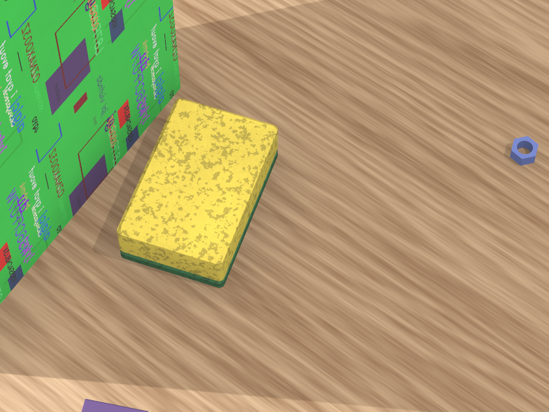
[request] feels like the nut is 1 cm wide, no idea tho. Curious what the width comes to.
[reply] 1.3 cm.
